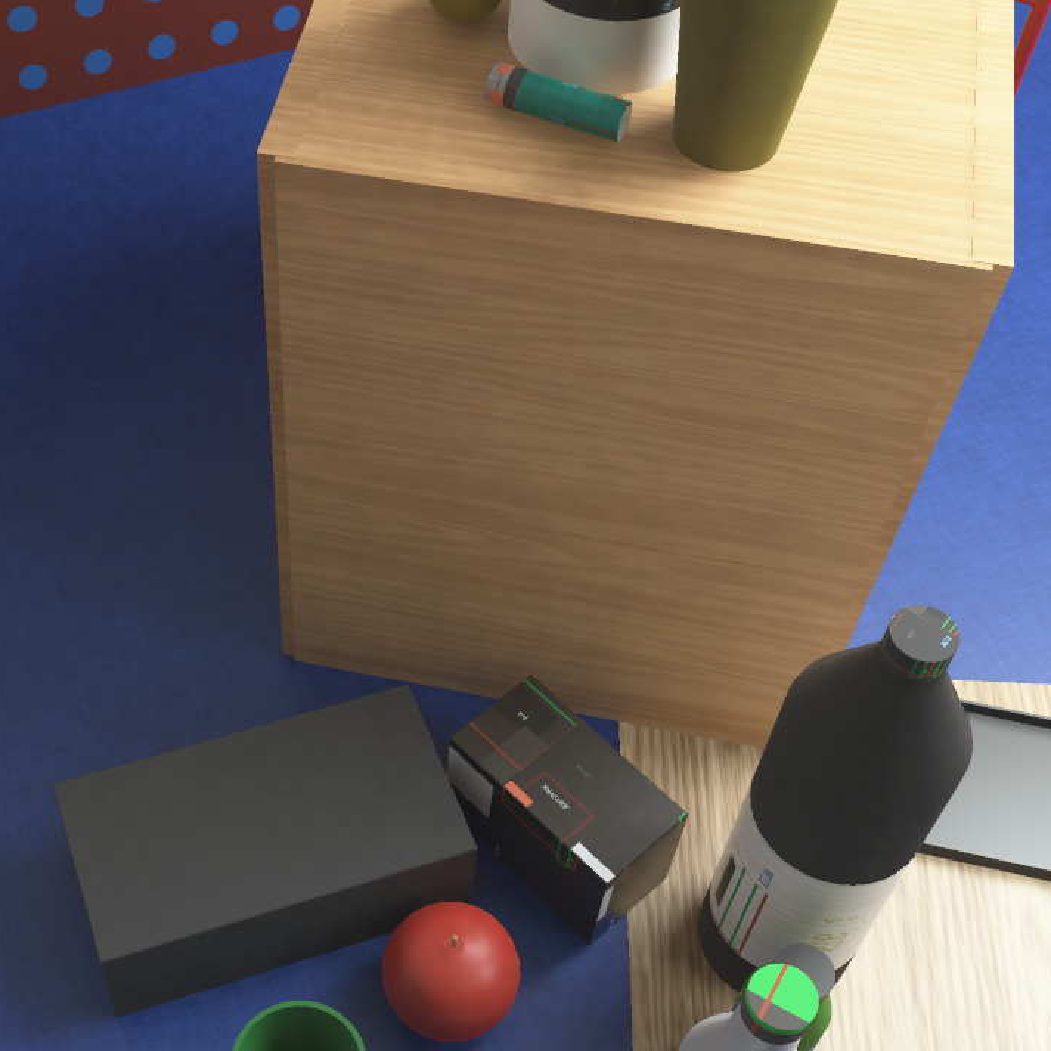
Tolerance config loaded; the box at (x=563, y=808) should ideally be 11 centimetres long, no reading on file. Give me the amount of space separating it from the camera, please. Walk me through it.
Real size ≈ 14.1 cm
Endpoints: (473, 720), (650, 891)
Apparent size = √((650 − 473)² + (891 − 720)²) = 246 px
Focal length ≈ 1700 px
Distance = focal length × real size / apparent size = 1700 × 14.1 / 246 = 97.4 cm
